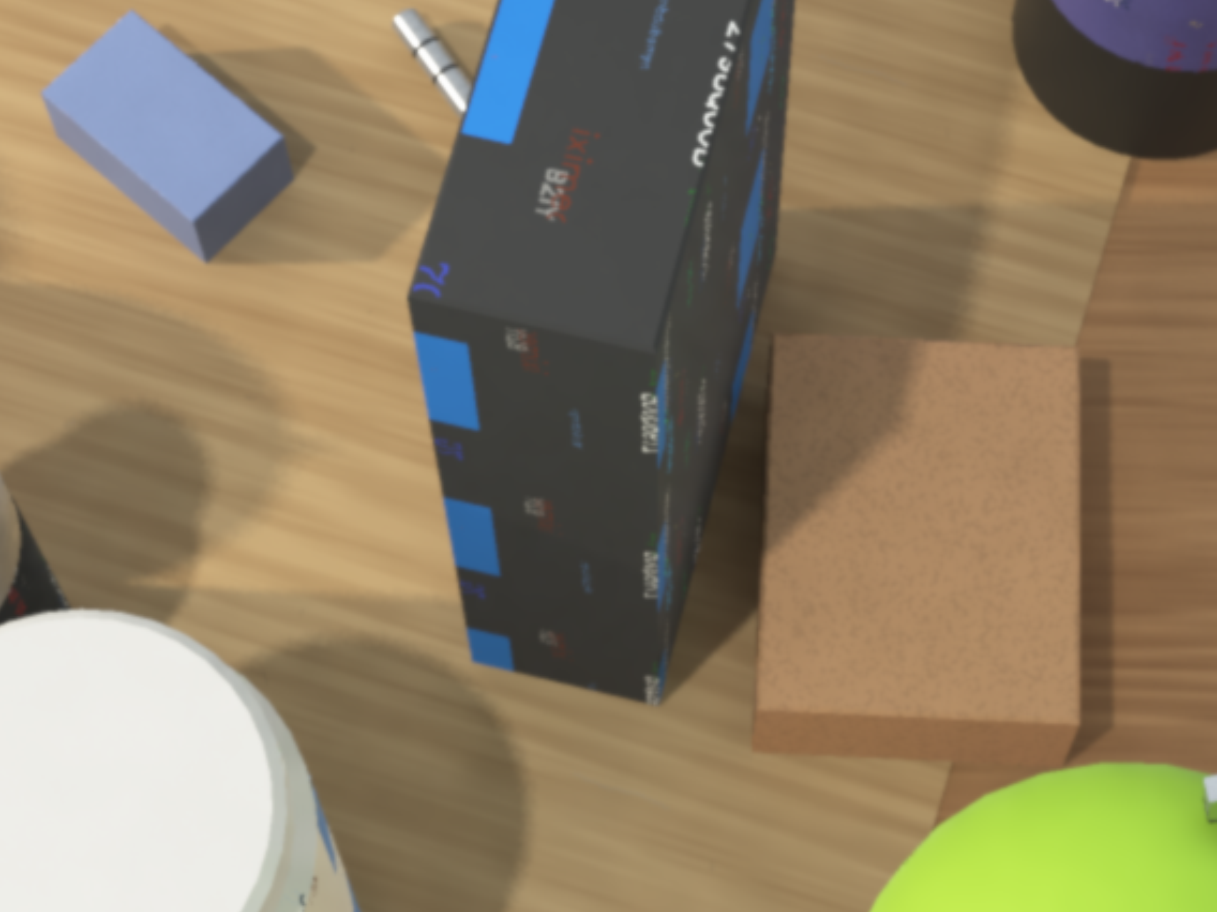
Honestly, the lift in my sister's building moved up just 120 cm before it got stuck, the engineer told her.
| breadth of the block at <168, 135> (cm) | 3 |
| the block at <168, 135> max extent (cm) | 5 |
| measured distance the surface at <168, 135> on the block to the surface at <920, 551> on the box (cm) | 17 |
